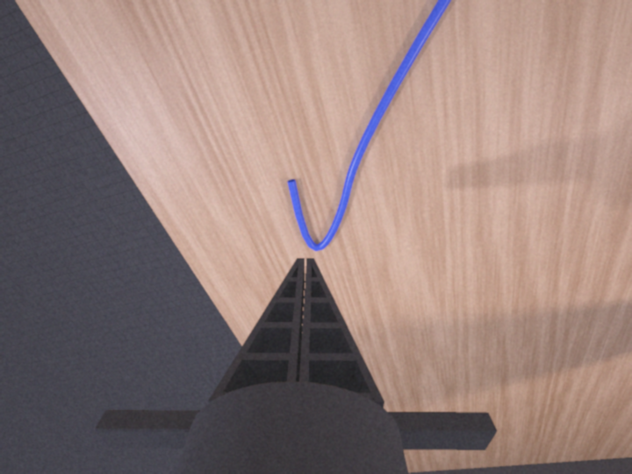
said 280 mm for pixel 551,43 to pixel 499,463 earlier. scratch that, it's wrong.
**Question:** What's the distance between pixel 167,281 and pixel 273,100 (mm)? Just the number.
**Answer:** 1551

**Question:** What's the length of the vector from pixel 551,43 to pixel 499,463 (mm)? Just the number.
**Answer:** 597

